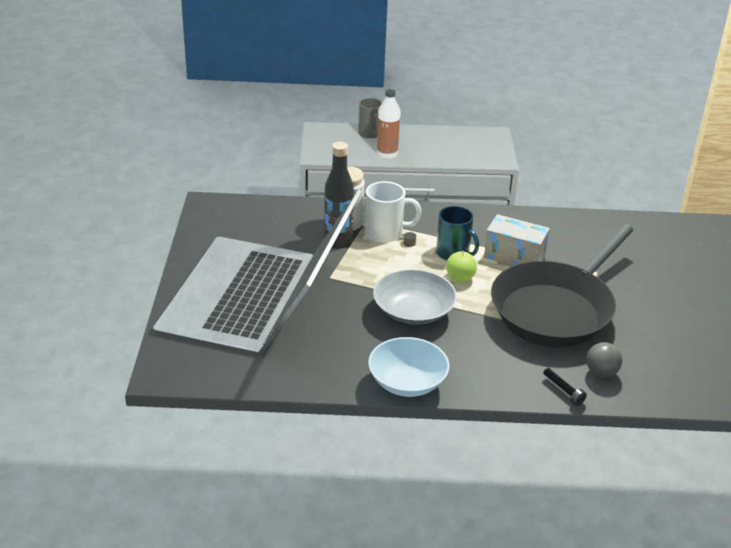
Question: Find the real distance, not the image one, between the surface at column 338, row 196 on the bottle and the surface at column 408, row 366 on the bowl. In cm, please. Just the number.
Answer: 42

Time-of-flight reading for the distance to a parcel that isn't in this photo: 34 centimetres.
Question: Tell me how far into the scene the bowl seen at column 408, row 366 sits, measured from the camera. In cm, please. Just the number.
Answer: 194

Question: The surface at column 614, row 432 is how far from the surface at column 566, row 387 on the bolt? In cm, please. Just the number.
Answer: 121

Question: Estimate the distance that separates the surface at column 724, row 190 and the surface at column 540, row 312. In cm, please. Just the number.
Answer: 107

